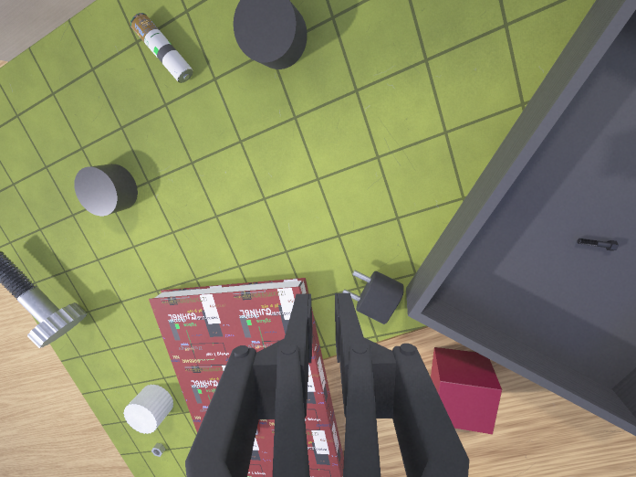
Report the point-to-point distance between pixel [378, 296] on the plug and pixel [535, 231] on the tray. 11.8 centimeters.
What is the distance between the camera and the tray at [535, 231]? 23.4 centimeters.
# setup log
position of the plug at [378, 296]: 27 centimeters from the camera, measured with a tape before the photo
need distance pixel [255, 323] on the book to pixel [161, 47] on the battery 23.9 centimeters.
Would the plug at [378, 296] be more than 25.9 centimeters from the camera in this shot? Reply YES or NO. YES.
